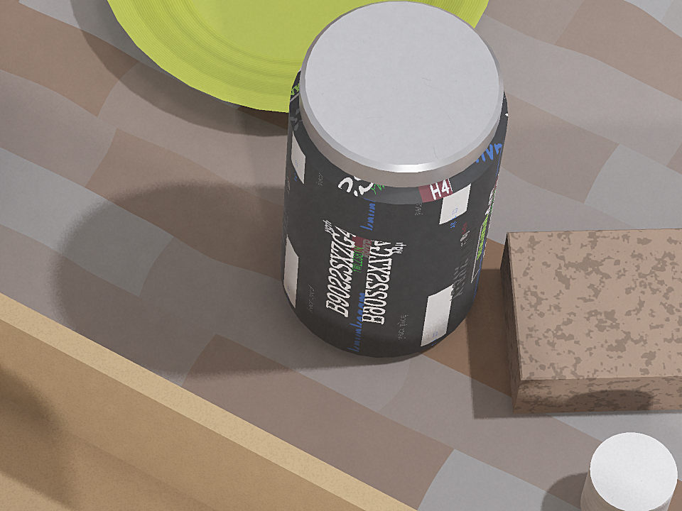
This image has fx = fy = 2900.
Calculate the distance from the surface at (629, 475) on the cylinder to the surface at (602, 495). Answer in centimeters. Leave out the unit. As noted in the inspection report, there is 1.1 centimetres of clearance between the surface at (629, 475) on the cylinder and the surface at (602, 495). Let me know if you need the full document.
1.1

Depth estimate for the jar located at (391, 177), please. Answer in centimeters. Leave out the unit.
84.5

